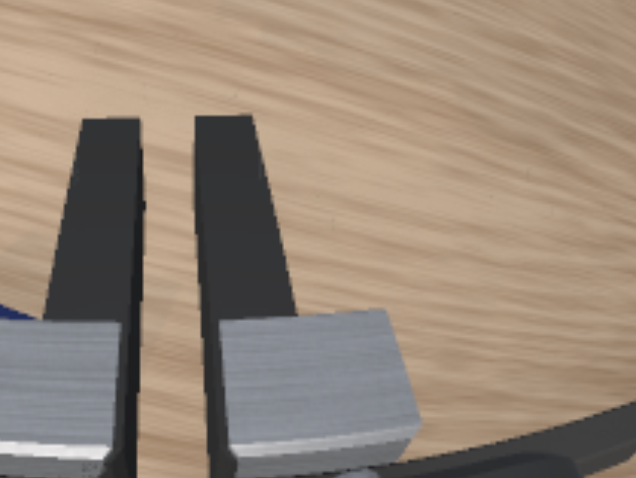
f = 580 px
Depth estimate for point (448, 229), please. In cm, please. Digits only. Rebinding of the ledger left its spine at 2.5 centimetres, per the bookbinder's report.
20.8
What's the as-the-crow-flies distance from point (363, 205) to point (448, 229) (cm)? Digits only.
3.5
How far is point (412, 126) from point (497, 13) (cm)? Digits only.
5.1
